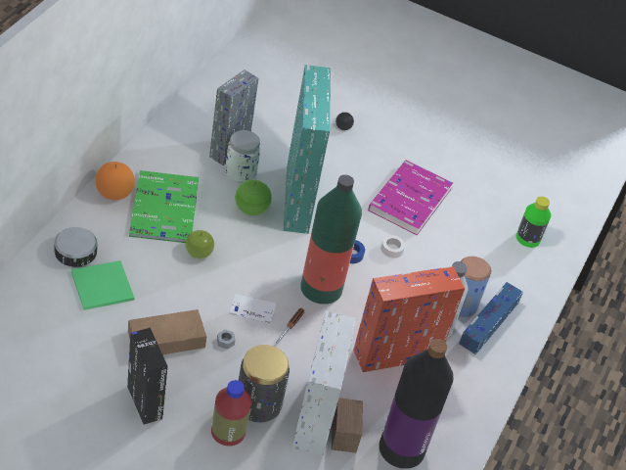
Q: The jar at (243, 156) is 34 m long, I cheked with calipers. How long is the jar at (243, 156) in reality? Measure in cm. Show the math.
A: 34 m can't be right, so I'll go by the picture.
Distance ≈ 266.4 cm
Edge pixels: (239, 180), (246, 131)
Apparent size = √((246 - 239)² + (180 - 131)²) = 49 px
Focal length ≈ 1220 px
Real size = distance · apparent size / focal length = 266.4 · 49 / 1220 = 10.7 cm
